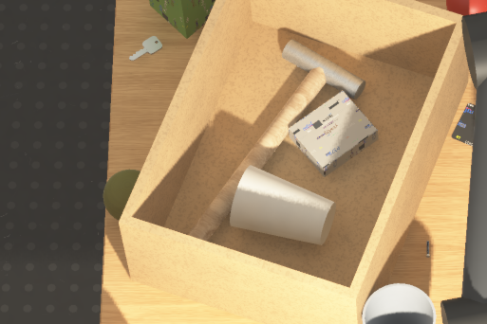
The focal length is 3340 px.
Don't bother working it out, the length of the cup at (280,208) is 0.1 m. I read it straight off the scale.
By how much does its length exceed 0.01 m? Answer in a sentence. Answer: That would be 0.09 m.
